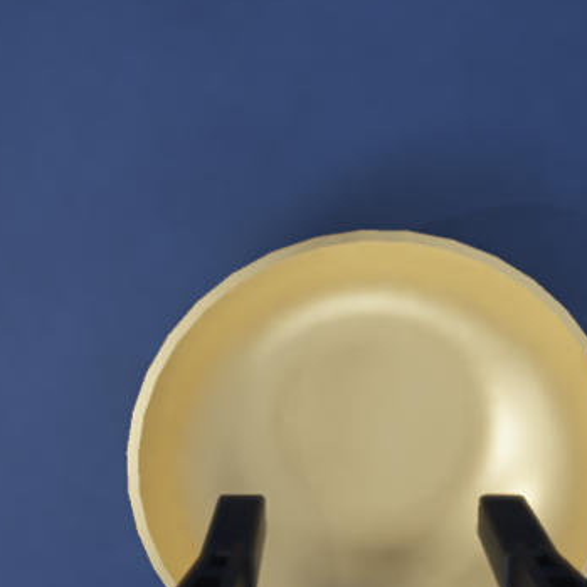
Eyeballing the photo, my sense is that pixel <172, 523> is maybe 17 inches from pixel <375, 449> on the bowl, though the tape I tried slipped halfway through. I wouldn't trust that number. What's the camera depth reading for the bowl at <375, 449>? 8 inches.
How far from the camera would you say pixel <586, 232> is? 7.3 inches.
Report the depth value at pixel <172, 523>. 7.3 inches.
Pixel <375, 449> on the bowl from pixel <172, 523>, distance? 2.8 inches.
